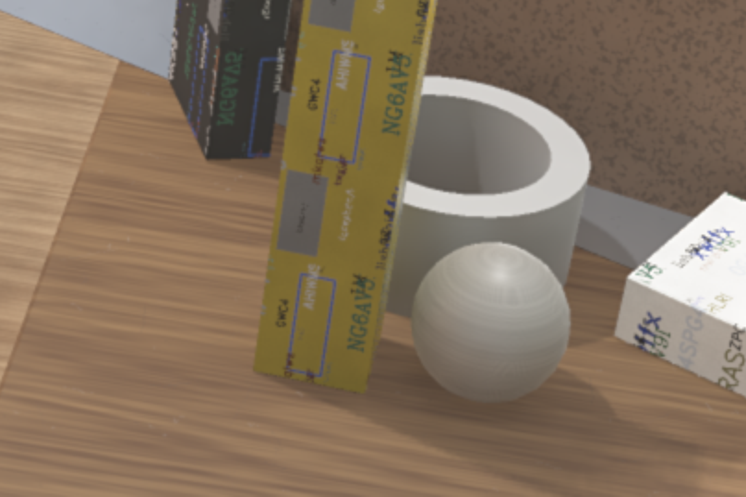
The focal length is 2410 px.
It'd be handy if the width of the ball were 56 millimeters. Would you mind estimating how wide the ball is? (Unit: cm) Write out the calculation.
Distance ≈ 84.8 cm
Edges: (419, 286), (559, 357)
Size in the image = √((559 − 419)² + (357 − 286)²) = 157 px
Real size = distance × size in the image ÷ focal length = 84.8 × 157 ÷ 2410 = 5.5 cm
